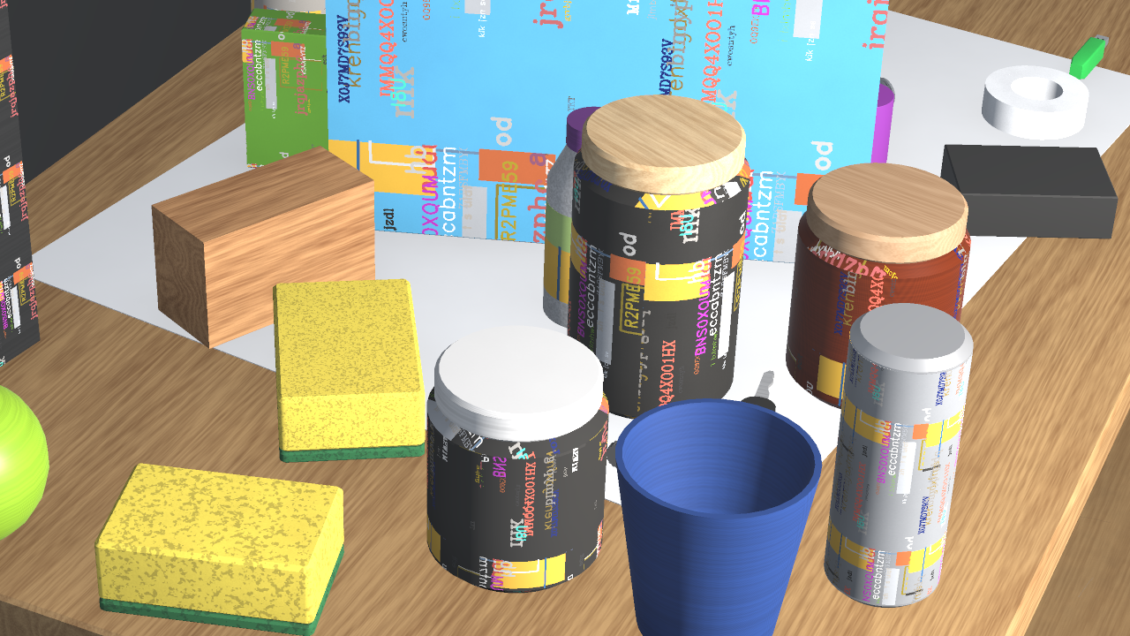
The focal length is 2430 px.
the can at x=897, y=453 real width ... 52 millimetres
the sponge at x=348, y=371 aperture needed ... 70 millimetres
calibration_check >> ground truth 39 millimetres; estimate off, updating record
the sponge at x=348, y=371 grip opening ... 39 millimetres
